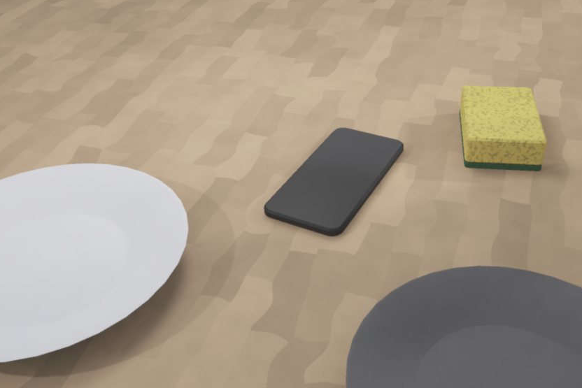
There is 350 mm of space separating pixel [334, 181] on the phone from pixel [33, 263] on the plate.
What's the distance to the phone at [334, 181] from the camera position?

The range from the camera to the phone at [334, 181] is 785 mm.

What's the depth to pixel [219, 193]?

The distance between the lens and pixel [219, 193] is 796 mm.

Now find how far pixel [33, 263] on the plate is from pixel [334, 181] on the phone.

The direct distance between pixel [334, 181] on the phone and pixel [33, 263] on the plate works out to 350 mm.

